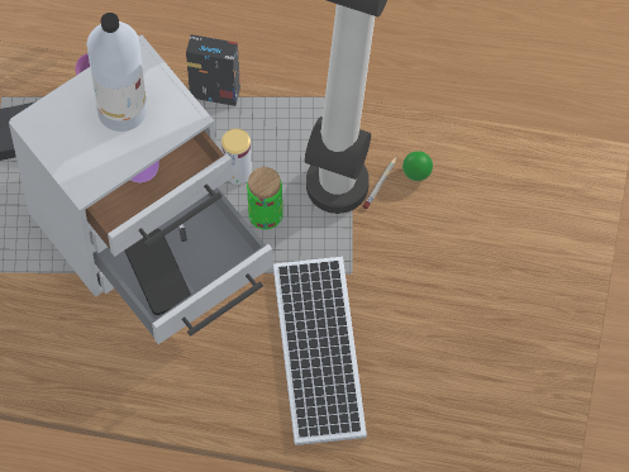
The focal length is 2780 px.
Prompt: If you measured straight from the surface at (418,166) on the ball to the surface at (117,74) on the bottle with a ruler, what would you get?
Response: 0.74 metres

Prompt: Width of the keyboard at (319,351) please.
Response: 0.13 metres

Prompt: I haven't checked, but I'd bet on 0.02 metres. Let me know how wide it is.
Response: 0.13 metres

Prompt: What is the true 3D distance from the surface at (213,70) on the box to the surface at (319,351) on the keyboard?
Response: 0.57 metres

